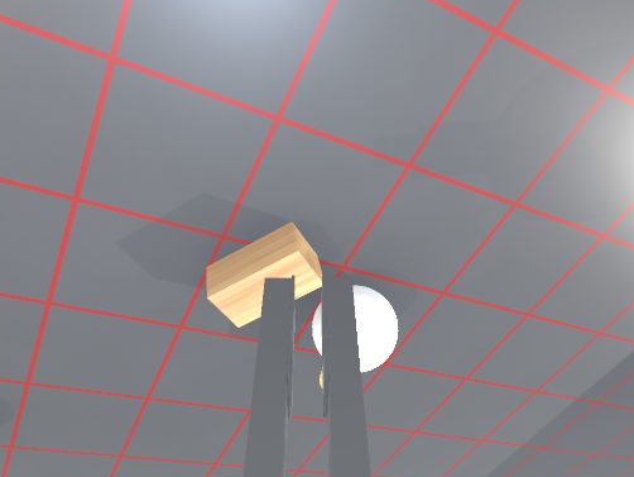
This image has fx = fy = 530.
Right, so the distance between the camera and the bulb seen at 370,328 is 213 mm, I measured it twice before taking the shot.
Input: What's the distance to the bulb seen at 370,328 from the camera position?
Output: 213 mm
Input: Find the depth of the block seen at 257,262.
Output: 204 mm
